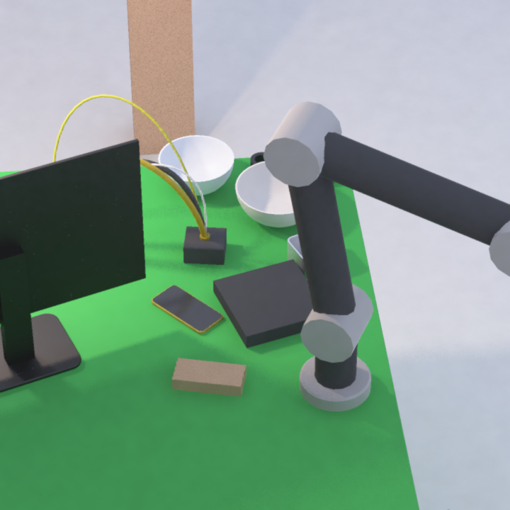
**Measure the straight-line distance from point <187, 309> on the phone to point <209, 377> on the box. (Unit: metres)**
~0.22 m

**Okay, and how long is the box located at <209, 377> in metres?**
~0.14 m

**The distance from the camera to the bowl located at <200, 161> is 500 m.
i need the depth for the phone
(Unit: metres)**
~4.07 m

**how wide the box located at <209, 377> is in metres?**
~0.07 m

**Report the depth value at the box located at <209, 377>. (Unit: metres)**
~3.9 m

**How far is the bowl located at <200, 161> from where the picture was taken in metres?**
I think there's been a mix-up: it looks like 4.42 m, not 500 m.

